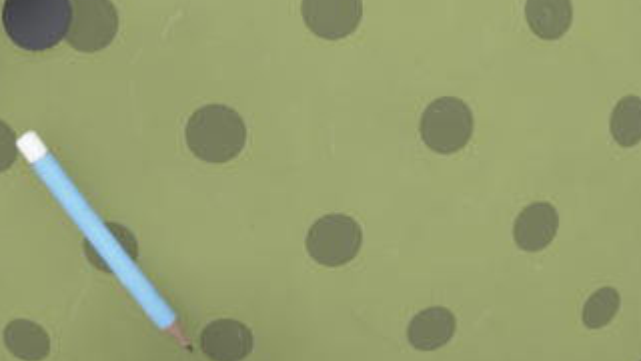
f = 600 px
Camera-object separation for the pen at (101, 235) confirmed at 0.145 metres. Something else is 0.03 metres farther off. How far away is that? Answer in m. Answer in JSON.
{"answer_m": 0.175}
